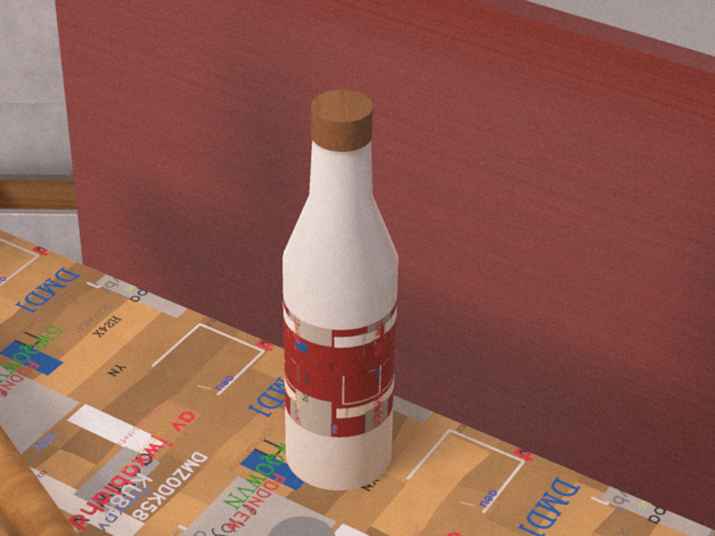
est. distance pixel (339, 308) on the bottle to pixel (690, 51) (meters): 0.32
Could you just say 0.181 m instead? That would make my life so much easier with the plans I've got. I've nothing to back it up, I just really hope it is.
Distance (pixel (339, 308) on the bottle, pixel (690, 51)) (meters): 0.32
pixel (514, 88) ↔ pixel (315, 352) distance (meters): 0.306
